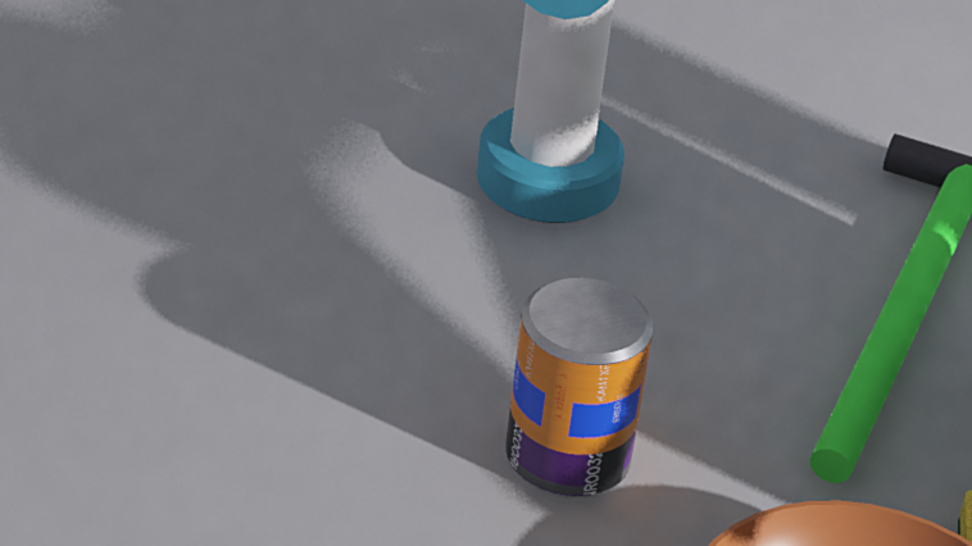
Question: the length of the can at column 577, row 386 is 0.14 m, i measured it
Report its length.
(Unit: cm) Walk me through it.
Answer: Physical span = 14.0 cm, as given
So the length is 14.0 cm.
